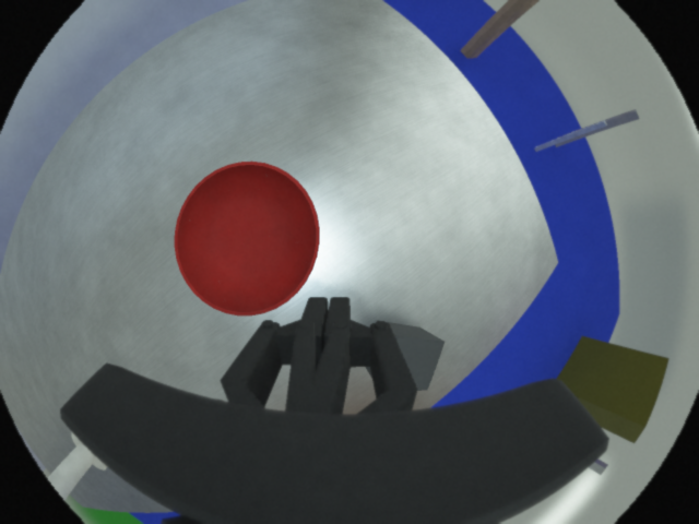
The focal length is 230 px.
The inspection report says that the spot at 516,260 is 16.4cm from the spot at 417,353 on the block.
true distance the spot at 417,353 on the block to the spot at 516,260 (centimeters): 16.4
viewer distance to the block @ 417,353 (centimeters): 14
